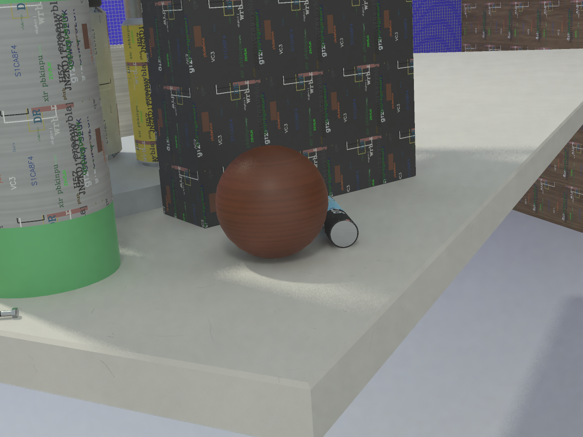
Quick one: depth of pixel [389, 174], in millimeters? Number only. 651
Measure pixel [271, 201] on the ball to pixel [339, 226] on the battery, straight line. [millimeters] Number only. 61
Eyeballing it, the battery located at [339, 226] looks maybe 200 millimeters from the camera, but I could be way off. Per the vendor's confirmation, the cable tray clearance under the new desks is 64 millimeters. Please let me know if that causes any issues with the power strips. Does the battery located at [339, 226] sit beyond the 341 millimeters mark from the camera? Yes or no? yes
